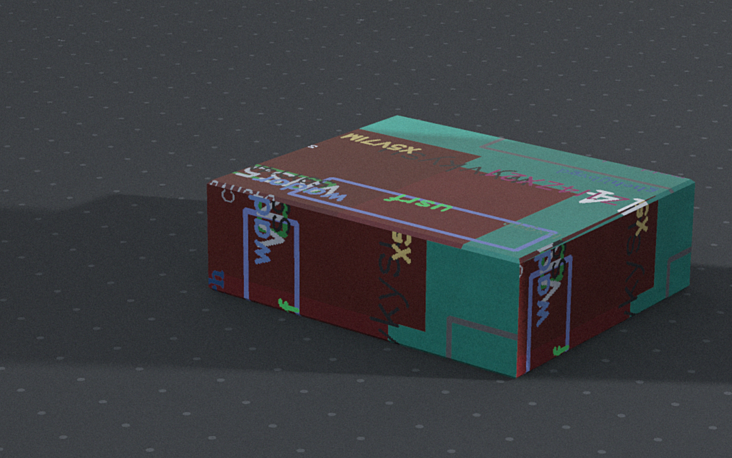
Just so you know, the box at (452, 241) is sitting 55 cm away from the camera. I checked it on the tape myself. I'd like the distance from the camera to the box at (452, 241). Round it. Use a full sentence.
The camera sees the box at (452, 241) at a depth of 55 cm.
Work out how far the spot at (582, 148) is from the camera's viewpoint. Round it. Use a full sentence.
In camera coordinates, the spot at (582, 148) has a depth of 74 cm.
